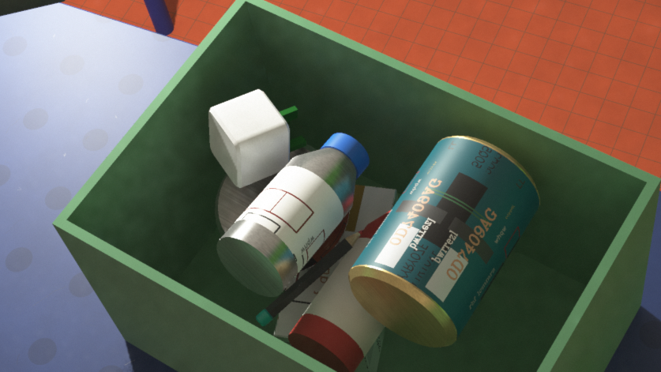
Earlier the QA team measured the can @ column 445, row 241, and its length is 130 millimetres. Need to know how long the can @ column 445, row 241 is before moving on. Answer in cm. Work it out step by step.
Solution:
Real span = 13.0 cm (given)
No estimate is needed, so the answer is 13.0 cm.
